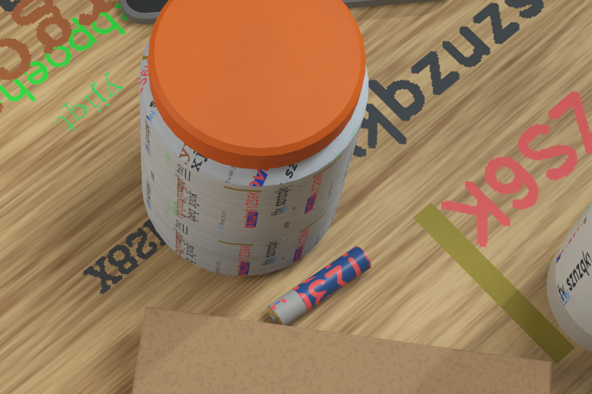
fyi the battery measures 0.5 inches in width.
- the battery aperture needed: 0.5 inches
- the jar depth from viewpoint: 24.3 inches
